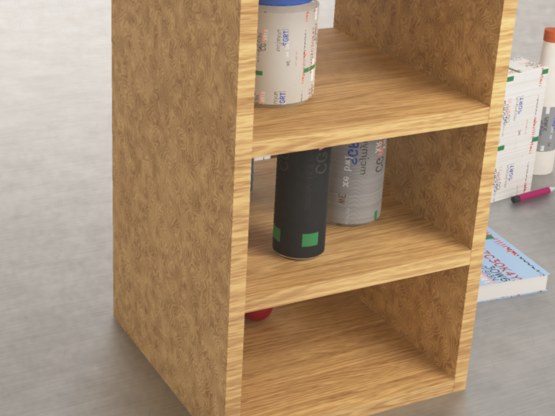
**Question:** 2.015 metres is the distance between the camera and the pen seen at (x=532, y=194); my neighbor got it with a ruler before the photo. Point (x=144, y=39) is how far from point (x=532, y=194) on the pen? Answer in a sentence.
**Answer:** The 3D distance between point (x=532, y=194) on the pen and point (x=144, y=39) comes to 0.924 metres.

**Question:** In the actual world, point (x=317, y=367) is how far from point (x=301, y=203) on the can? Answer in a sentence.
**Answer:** The straight-line distance between point (x=301, y=203) on the can and point (x=317, y=367) is 0.263 metres.

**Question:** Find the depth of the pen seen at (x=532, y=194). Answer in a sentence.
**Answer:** The scene depth at the pen seen at (x=532, y=194) is 2.015 metres.

